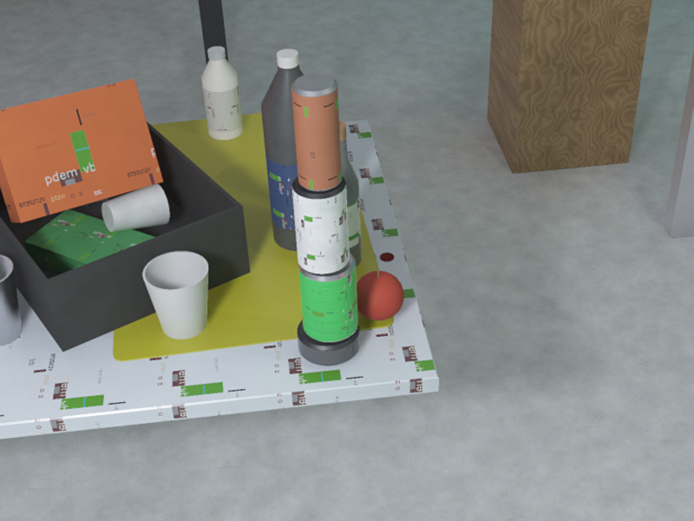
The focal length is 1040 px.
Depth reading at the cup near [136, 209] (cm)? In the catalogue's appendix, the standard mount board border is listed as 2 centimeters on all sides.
158 centimeters
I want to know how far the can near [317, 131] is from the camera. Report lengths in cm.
120 centimeters
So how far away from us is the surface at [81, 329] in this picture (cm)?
144 centimeters
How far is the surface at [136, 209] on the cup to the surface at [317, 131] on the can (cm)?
49 centimeters
